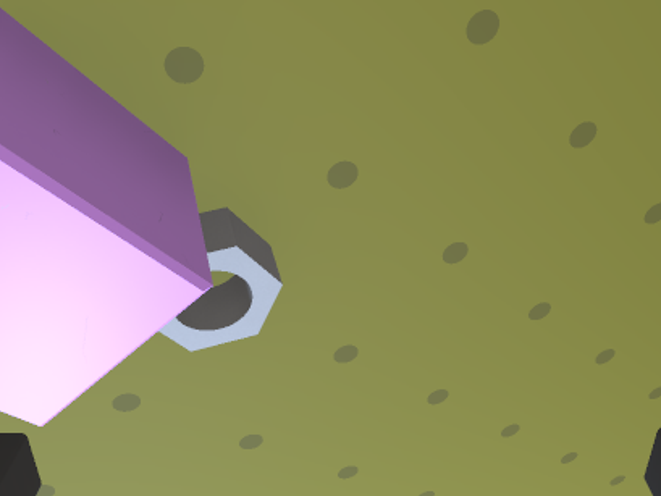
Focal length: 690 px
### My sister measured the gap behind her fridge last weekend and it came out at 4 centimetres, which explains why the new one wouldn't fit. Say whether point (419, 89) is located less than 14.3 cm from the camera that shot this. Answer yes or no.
No

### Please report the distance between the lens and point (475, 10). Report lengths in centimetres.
16.6 cm

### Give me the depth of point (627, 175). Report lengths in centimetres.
21.3 cm

